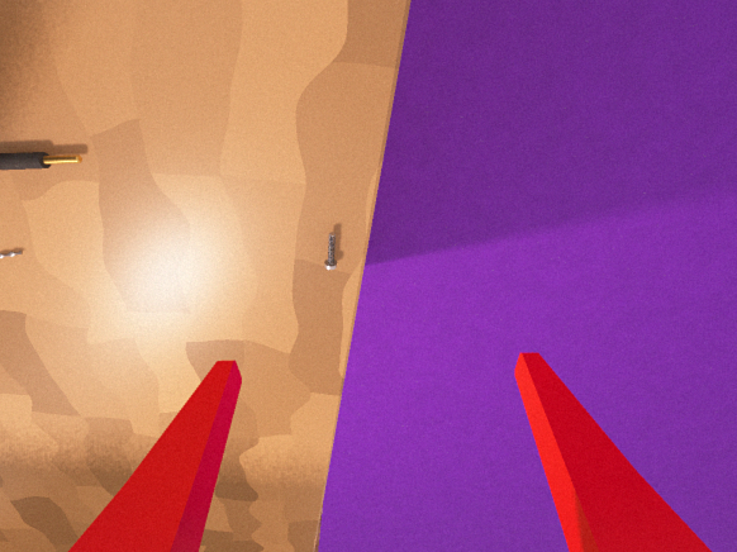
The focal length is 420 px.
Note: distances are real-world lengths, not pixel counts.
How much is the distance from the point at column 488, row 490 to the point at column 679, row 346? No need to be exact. Straight line: 123 cm.
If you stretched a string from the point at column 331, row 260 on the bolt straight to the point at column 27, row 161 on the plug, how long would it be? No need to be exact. I get 16 cm.
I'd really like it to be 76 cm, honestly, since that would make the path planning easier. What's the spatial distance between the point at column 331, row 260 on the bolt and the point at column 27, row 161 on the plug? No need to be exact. 16 cm
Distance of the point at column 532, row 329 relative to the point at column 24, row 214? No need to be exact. Around 144 cm, point to point.
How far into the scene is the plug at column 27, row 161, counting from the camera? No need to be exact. Depth: 21 cm.
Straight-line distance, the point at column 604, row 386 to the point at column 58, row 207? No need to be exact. That's roughly 184 cm.
